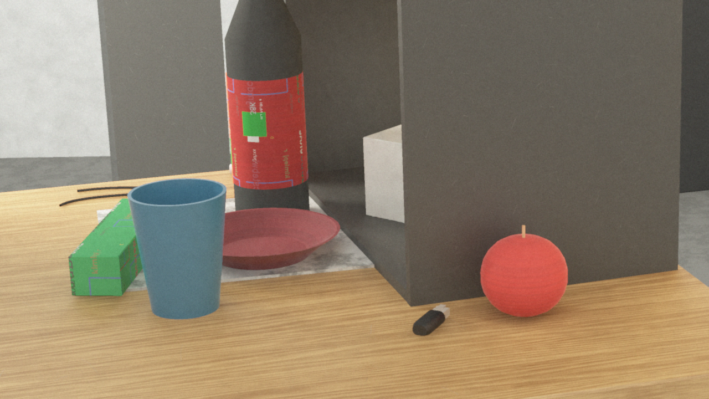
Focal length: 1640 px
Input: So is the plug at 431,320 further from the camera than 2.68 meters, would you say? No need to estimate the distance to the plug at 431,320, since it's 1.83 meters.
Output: Nope.
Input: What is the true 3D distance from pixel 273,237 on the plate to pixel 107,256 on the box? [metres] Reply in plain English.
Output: It comes to 0.27 meters.
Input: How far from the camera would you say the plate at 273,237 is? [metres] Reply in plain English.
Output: That's 2.16 meters.
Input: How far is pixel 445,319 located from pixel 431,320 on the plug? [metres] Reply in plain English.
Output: It comes to 0.03 meters.
